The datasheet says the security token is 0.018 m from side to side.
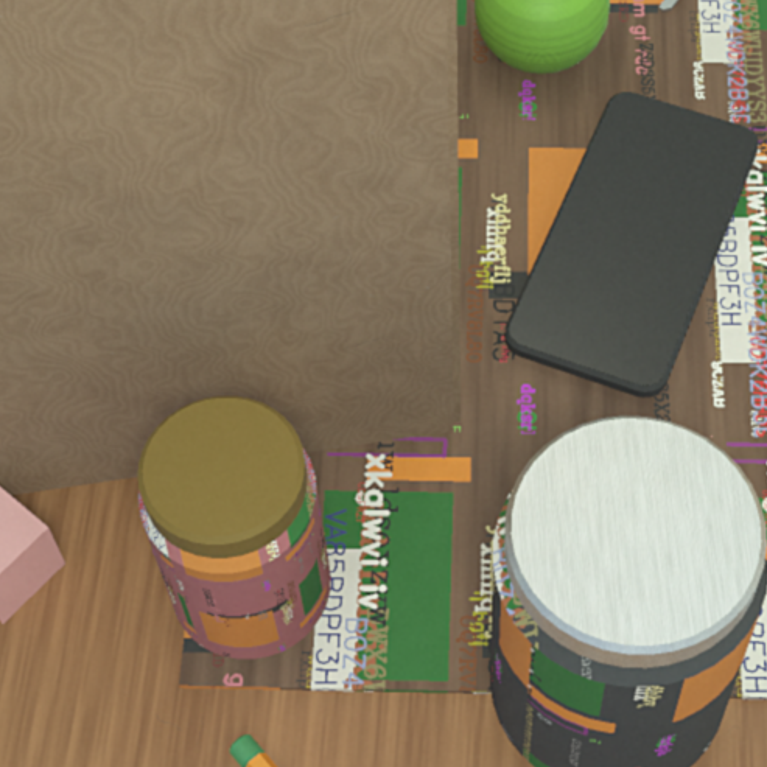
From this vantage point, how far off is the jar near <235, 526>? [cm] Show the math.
Actual span ≈ 5.8 cm
Endpoints: (155, 554), (317, 500)
Apparent span = √((317 − 155)² + (554 − 500)²) = 171 px
Focal length ≈ 1780 px
Depth = focal length × actual span / apparent span = 1780 × 5.8 / 171 = 60.4 cm
